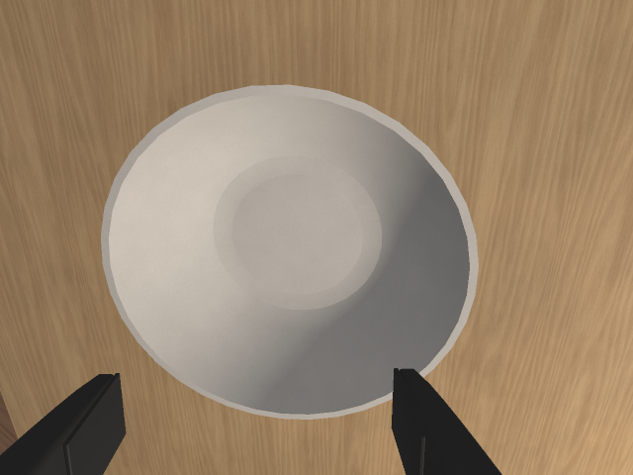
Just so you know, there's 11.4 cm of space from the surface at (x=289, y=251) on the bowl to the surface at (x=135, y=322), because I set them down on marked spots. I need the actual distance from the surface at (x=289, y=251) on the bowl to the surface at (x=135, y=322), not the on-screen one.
11.4 cm

